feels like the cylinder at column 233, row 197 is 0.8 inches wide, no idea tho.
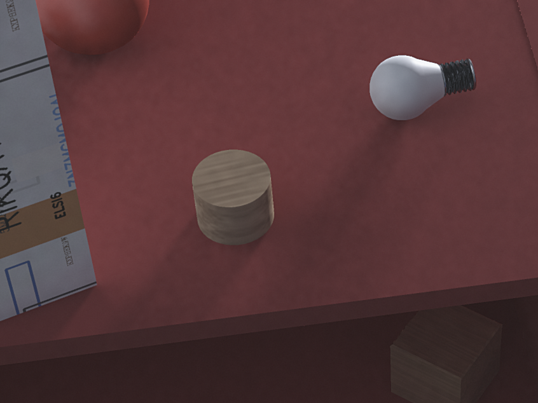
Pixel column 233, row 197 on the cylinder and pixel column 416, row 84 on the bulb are 4.5 inches apart.
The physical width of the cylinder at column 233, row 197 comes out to 1.4 inches.
